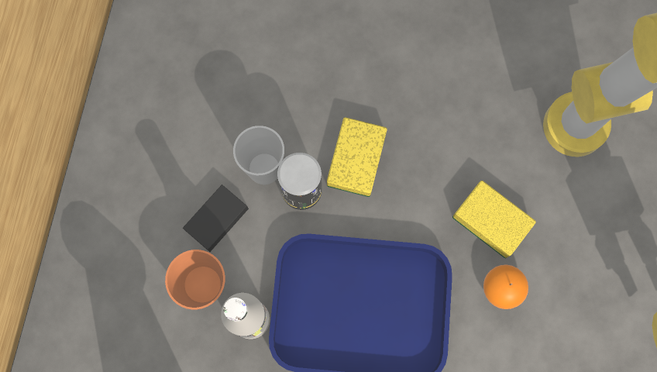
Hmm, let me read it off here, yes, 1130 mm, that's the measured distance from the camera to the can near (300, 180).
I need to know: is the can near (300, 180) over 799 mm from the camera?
yes
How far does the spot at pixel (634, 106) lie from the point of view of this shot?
1076 mm
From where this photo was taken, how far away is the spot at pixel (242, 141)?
1168 mm
